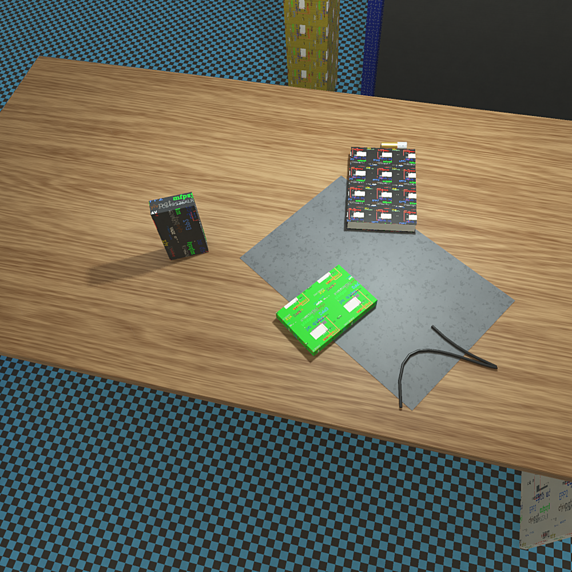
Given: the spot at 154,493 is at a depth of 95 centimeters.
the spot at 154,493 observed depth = 95 centimeters
